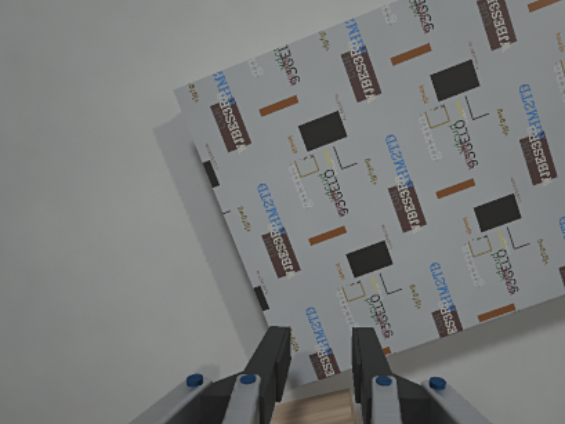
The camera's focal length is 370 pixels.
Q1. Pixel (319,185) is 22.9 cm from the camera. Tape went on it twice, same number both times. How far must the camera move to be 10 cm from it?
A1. 12.9 cm

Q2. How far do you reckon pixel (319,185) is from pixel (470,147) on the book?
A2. 9.3 cm

